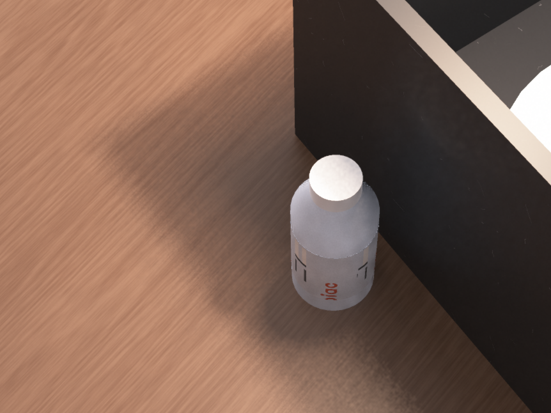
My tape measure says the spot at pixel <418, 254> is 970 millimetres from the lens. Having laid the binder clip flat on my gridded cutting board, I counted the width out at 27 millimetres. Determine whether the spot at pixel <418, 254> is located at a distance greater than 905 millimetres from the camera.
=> yes
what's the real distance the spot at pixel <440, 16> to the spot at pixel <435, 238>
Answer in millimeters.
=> approximately 195 millimetres
